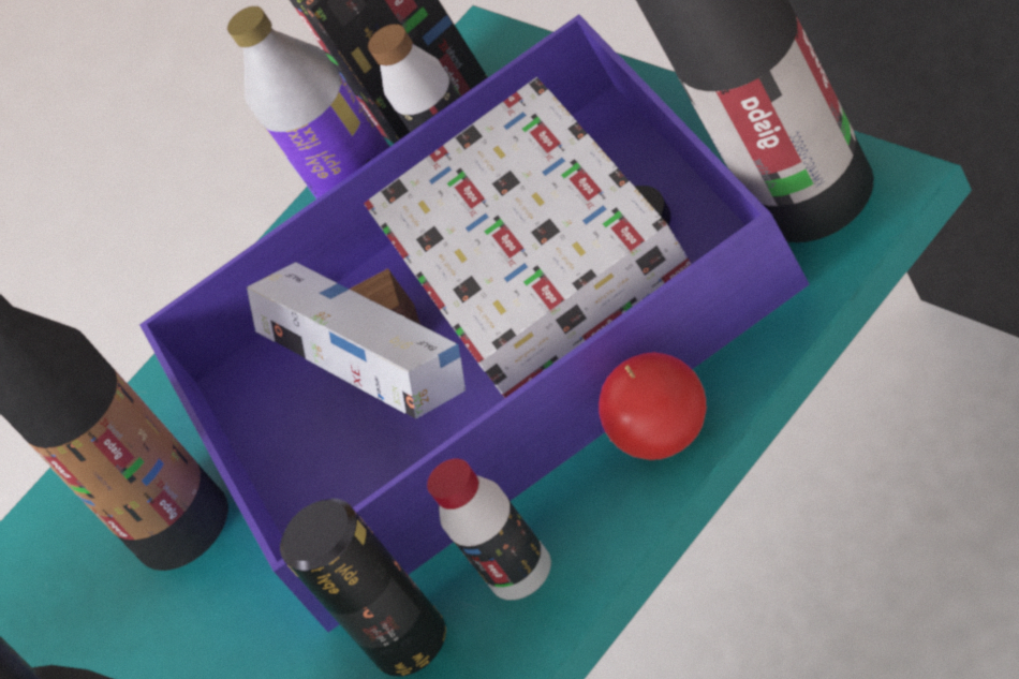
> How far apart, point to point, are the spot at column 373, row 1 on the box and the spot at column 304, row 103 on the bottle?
They're about 0.11m apart.
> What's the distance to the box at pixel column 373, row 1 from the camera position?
It's roughly 1.87m from the lens.
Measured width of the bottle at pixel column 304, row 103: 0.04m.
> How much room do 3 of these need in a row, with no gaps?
That comes to 0.12m.
